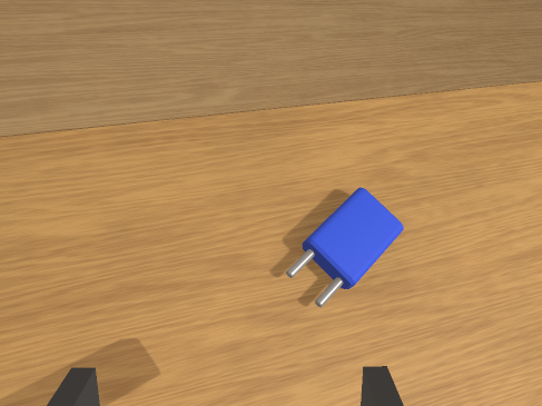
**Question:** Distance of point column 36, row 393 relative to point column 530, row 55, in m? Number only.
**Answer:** 1.999

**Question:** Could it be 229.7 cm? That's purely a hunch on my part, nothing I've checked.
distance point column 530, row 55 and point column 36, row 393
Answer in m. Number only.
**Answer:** 1.999

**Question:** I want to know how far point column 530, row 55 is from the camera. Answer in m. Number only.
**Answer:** 1.747

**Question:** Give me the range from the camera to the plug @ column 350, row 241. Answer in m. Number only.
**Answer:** 0.224

